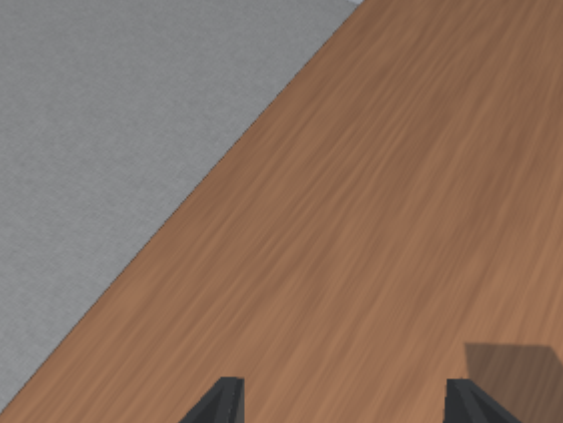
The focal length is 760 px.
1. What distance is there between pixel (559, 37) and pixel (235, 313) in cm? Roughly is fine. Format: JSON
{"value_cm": 52}
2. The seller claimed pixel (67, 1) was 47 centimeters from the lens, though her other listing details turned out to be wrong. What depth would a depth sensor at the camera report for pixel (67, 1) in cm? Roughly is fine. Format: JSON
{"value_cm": 175}
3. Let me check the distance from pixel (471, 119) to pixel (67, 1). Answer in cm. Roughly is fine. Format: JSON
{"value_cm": 133}
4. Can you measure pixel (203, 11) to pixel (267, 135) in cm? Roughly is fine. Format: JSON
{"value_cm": 121}
